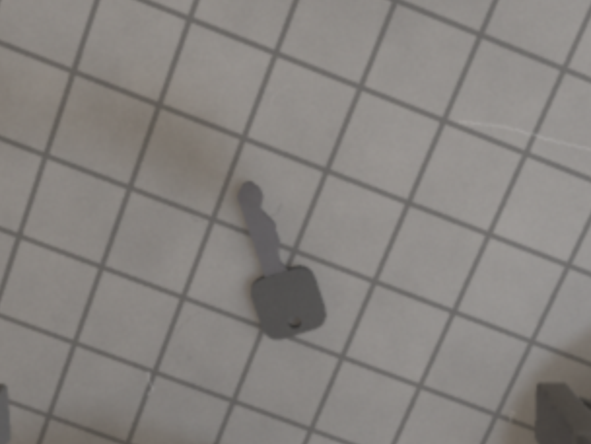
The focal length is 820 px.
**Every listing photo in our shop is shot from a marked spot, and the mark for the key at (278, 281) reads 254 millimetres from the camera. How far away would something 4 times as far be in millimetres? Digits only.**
1016

